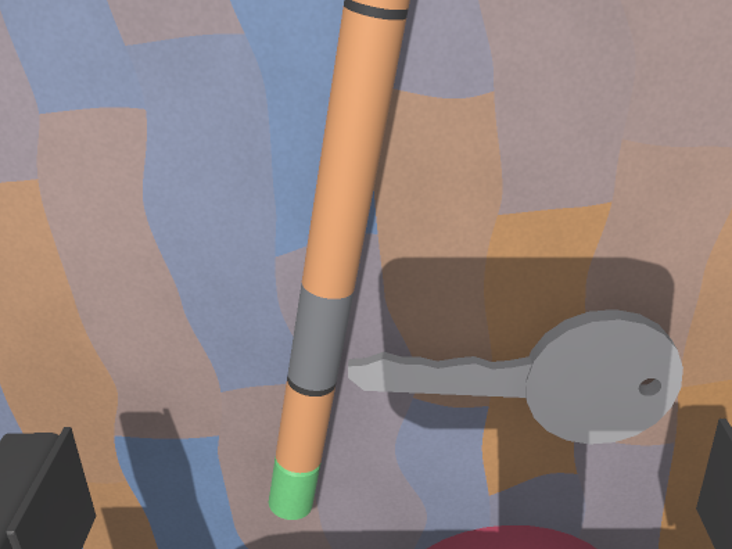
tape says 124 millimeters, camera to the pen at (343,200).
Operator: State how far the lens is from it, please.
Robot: 124 millimeters.
